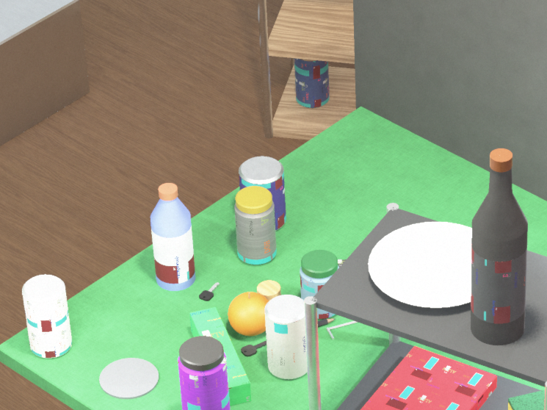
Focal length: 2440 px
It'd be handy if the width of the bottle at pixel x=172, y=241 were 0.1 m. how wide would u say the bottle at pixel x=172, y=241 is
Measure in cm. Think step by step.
Distance from the camera: about 386.7 cm
Opposite edges: (152, 238), (192, 235)
Size in the image = sqrt((192 - 152)^2 + (238 - 235)^2) = 40 px
True size = distance from the camera * size in the image / focal length = 386.7 * 40 / 2440 = 6.3 cm
